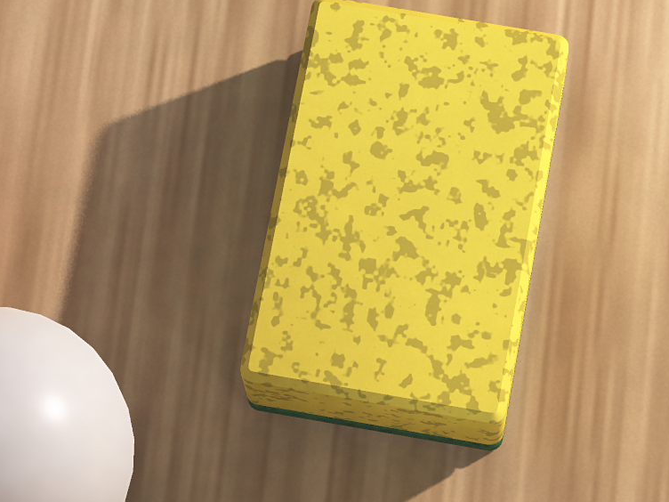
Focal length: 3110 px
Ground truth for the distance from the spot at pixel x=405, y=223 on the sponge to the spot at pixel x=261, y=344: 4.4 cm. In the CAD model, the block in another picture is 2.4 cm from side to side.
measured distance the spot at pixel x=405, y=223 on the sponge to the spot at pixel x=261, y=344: 4.4 cm.
